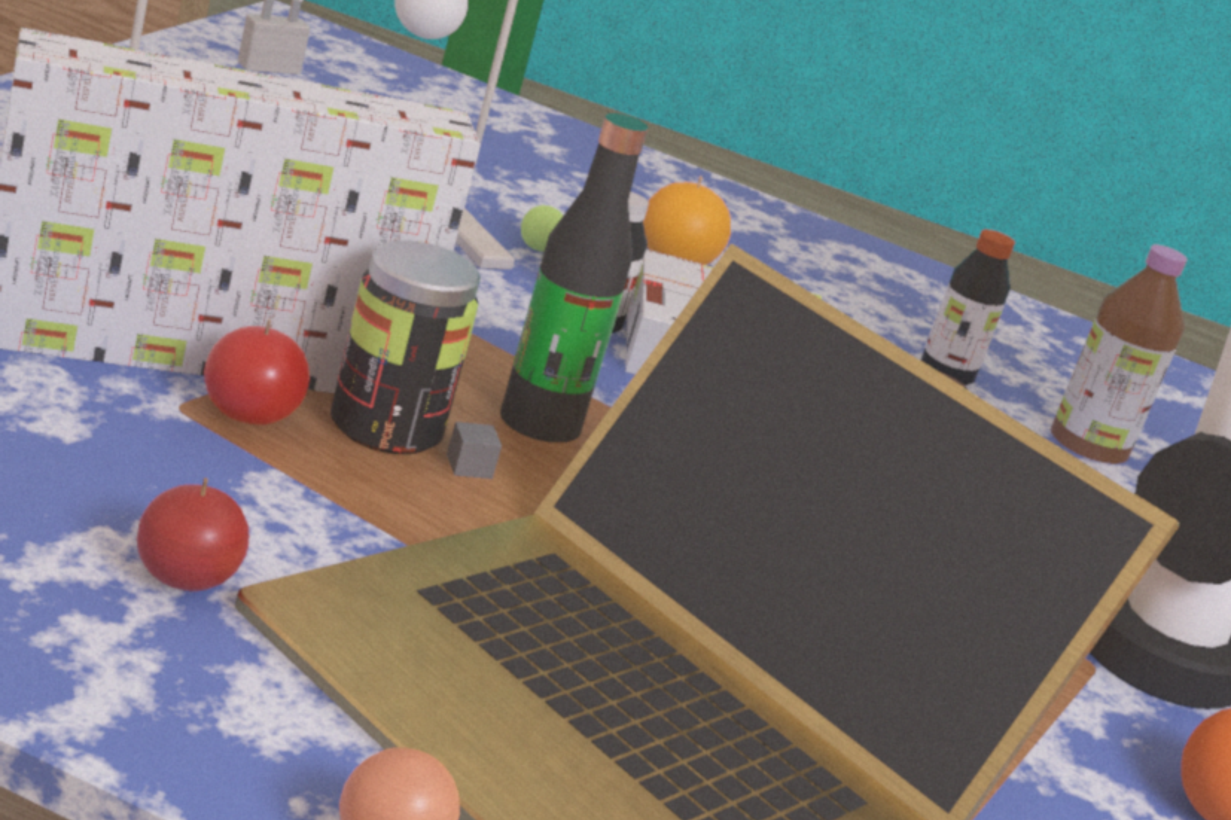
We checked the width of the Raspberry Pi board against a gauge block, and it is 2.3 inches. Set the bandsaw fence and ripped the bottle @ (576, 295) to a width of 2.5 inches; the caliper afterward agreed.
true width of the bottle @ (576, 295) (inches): 2.5
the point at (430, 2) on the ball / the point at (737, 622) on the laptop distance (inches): 26.7
